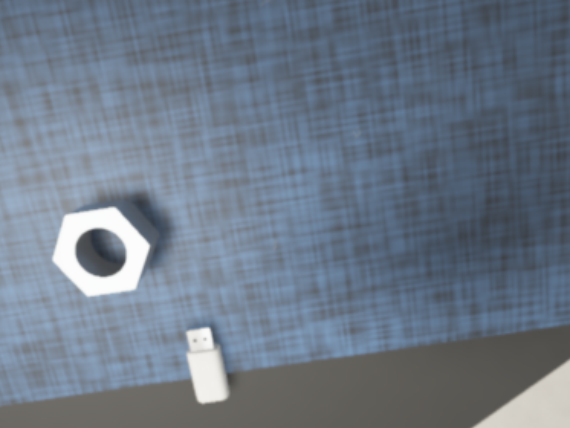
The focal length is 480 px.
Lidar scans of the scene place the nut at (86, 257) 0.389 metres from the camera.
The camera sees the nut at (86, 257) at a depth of 0.389 metres.
